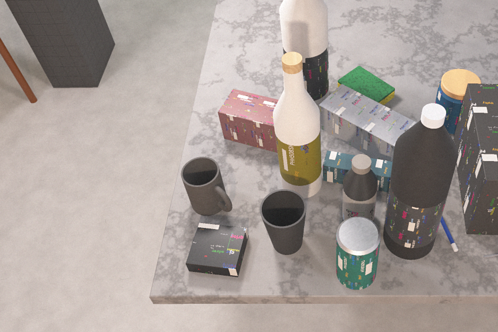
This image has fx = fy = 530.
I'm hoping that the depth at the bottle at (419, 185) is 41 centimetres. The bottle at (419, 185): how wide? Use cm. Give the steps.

Distance from the camera ≈ 75.2 cm
Edges: (391, 177), (449, 185)
Span in pixels = √((449 − 391)² + (185 − 177)²) = 59 px
Real span = distance from the camera × span in pixels / focal length = 75.2 × 59 / 530 = 8.4 cm
